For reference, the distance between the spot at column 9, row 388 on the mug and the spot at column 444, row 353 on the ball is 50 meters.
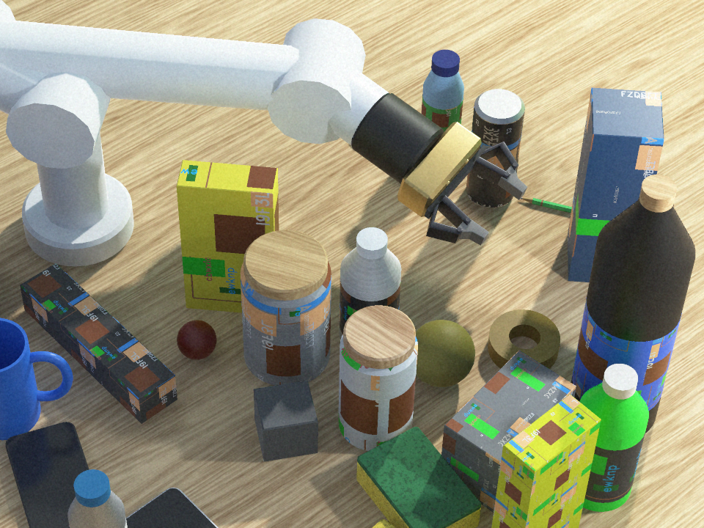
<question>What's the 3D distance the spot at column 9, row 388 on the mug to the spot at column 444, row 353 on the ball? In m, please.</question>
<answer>I think there's been a mix-up: it looks like 0.41 meters, not 50 meters.</answer>
